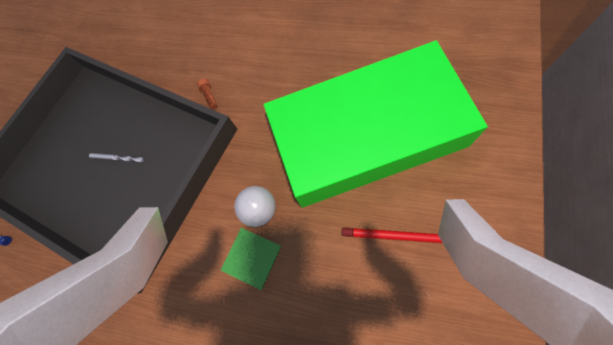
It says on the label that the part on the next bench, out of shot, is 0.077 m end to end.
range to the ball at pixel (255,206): 0.324 m
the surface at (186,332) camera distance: 0.336 m
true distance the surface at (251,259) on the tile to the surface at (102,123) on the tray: 0.266 m
